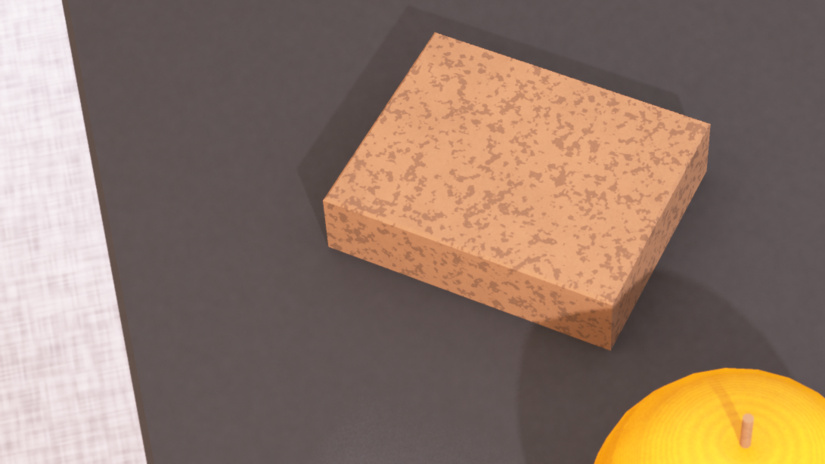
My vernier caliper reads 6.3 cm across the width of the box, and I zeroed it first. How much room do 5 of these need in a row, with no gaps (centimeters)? 31.5 cm
